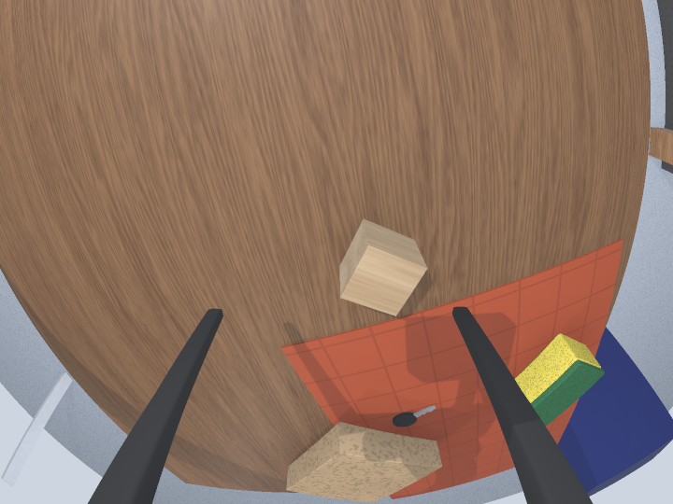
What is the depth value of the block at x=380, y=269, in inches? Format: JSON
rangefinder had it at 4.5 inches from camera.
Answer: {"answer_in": 4.5}
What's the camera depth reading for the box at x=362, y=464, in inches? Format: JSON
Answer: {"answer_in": 7.5}
